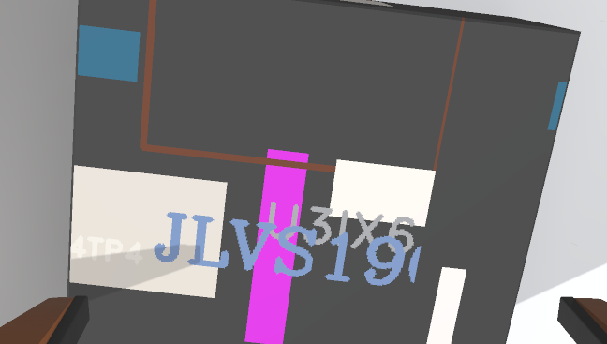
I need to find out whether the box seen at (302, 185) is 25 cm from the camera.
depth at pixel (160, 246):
19.3 cm
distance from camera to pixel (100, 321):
19.9 cm
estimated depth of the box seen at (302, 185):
18.9 cm
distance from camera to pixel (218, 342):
20.2 cm
